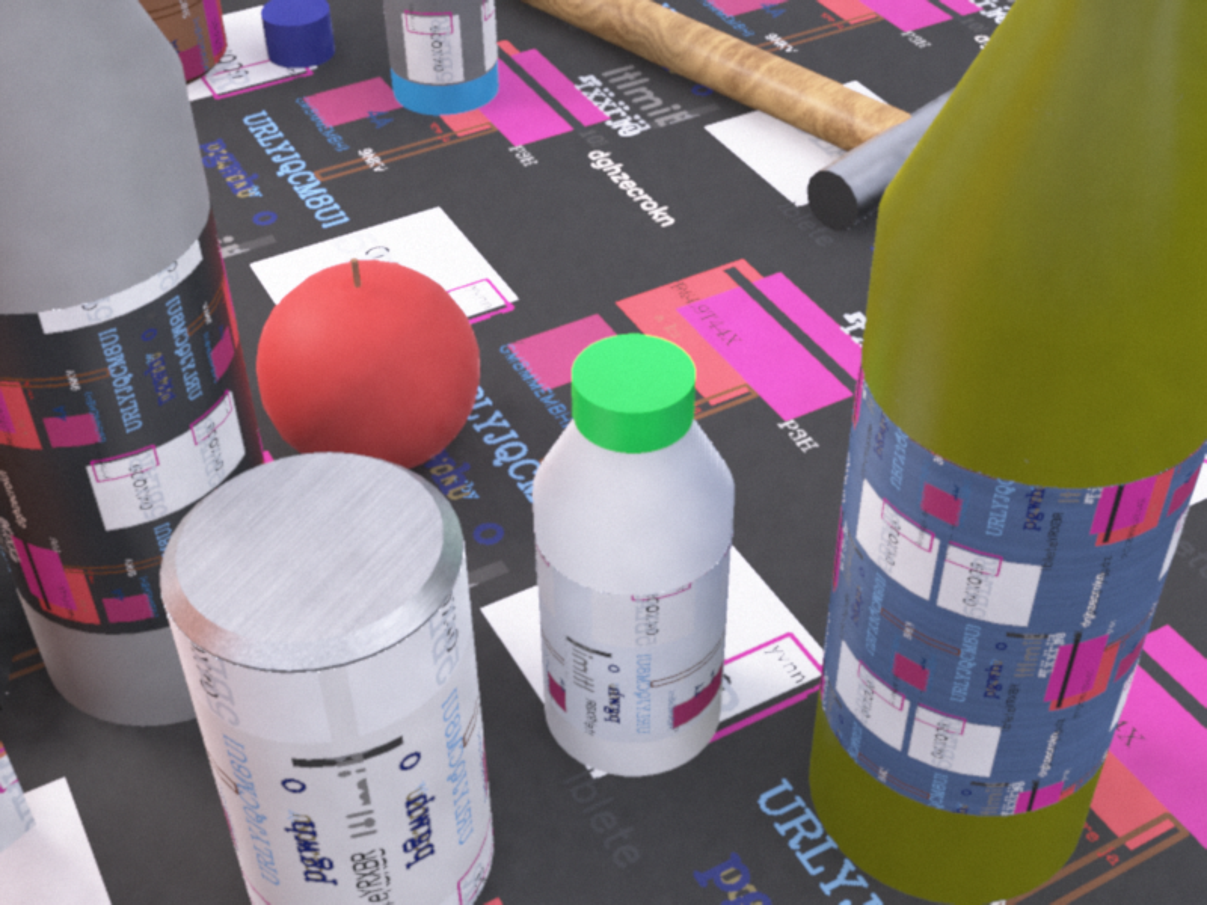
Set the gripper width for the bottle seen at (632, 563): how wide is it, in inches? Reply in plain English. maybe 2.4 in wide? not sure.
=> Roughly 2 in.
